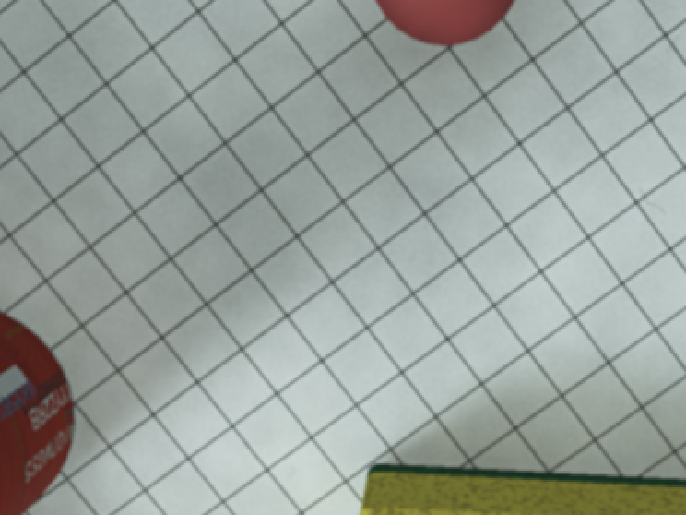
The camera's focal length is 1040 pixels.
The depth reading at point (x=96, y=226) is 305 mm.
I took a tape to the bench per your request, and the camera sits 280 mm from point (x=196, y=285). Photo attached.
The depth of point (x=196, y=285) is 280 mm.
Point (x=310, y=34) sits 266 mm from the camera.
